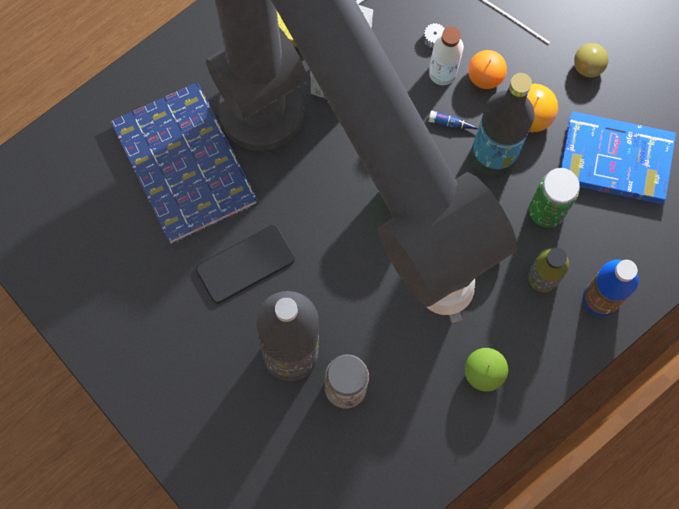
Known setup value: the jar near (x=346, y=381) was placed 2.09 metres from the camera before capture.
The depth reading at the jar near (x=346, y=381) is 2.09 metres.
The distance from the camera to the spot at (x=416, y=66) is 2.39 metres.
